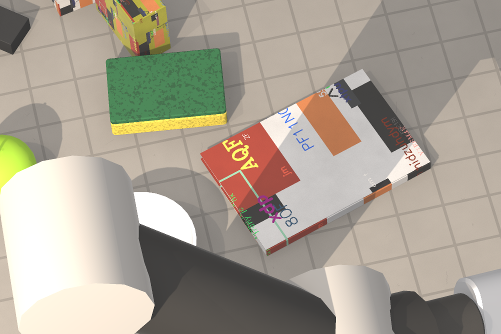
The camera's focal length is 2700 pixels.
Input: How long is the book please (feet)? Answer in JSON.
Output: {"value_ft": 0.6}
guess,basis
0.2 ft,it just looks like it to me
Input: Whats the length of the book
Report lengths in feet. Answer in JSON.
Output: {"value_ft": 0.6}
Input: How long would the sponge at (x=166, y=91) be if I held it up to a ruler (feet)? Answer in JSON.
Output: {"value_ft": 0.4}
